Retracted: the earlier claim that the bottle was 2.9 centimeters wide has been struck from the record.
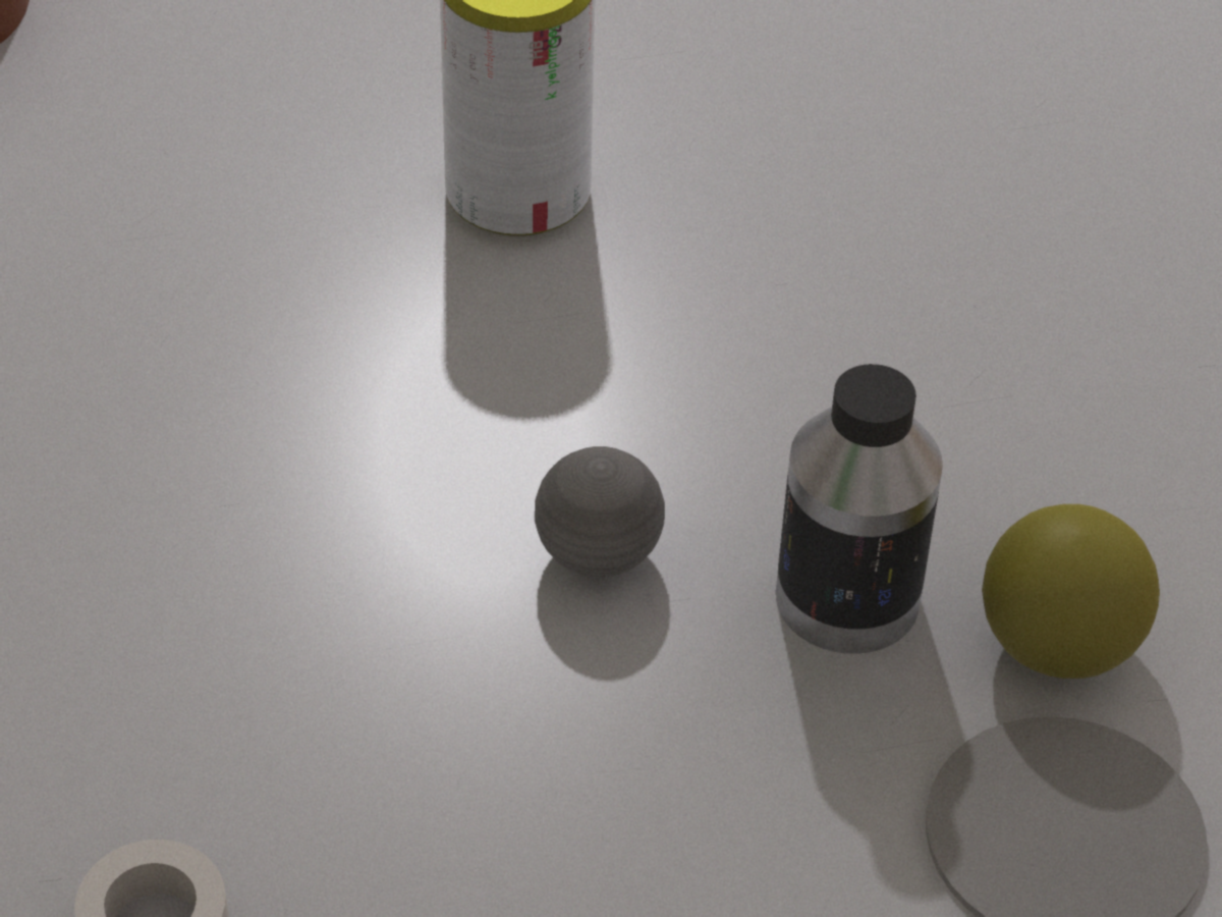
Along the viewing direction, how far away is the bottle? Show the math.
Actual size ≈ 5.6 cm
Endpoints: (785, 498), (933, 519)
Size in the image = √((933 − 785)² + (519 − 498)²) = 149 px
Focal length ≈ 2710 px
Depth = focal length × actual size ÷ size in the image = 2710 × 5.6 ÷ 149 = 101.9 cm
